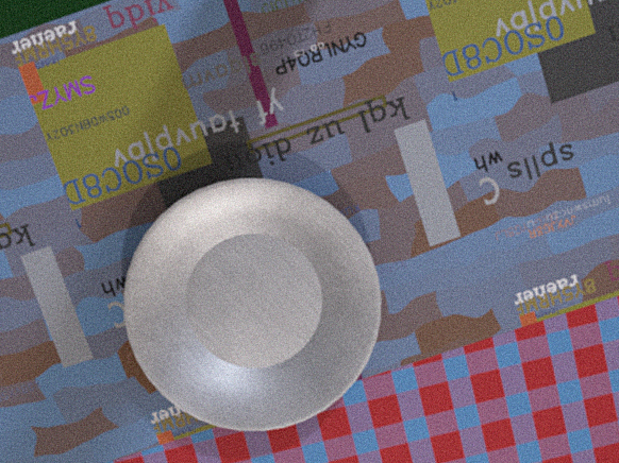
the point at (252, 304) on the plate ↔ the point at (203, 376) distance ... 5 cm.
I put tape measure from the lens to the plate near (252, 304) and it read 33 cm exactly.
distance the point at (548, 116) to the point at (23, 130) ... 30 cm.
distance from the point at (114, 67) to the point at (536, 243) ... 26 cm.
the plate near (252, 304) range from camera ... 33 cm.
